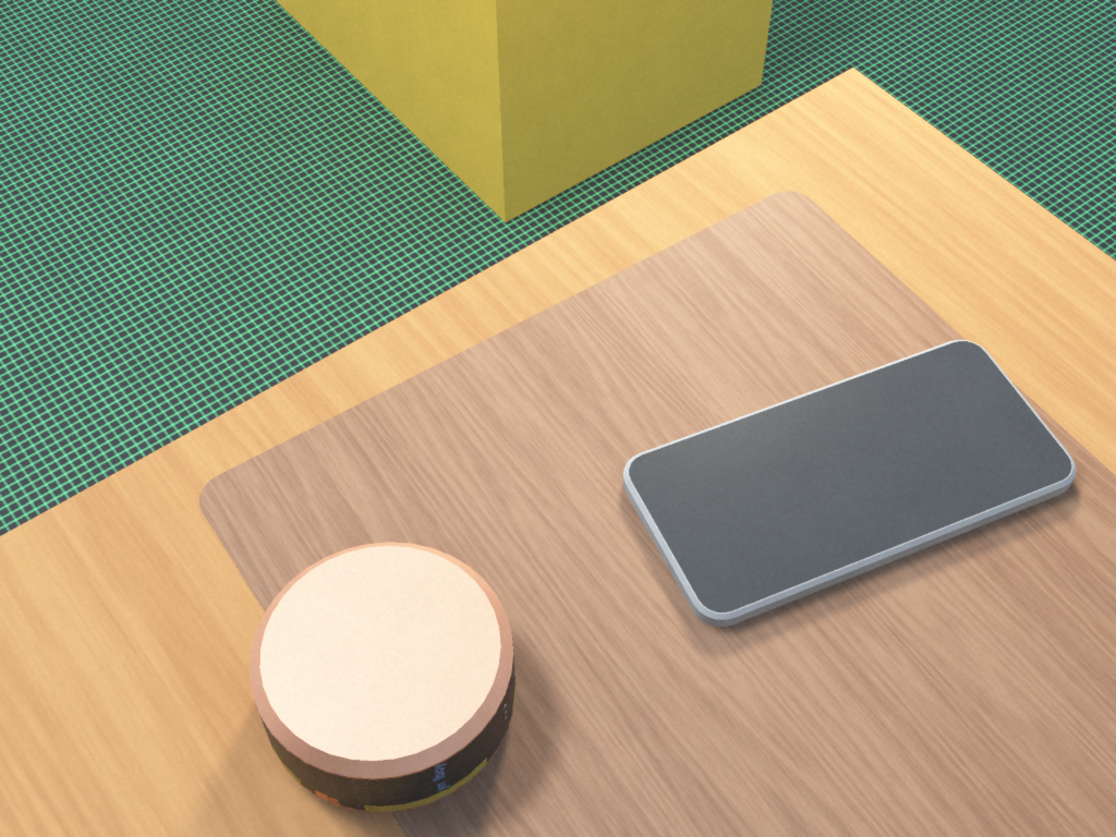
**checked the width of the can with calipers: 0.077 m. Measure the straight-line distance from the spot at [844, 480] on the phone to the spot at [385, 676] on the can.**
About 0.174 m

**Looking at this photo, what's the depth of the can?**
About 0.427 m

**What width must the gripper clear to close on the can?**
0.077 m

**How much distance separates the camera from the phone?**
About 0.499 m

